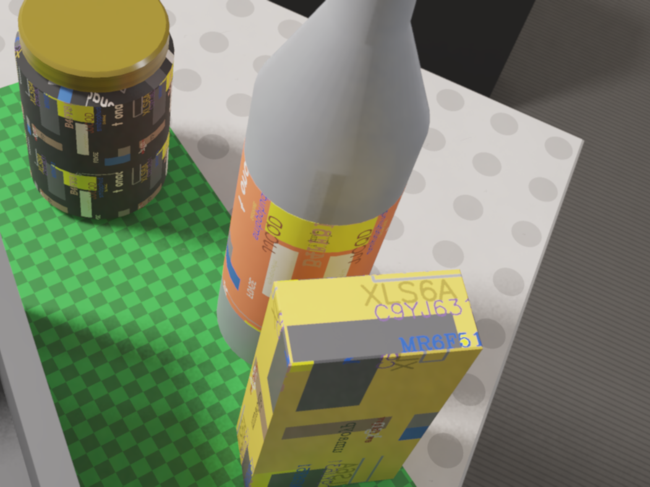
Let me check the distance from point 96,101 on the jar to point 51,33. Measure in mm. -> 39
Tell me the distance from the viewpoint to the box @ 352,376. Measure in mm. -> 386
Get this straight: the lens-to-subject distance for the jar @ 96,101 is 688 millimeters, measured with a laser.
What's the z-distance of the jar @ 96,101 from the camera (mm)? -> 688
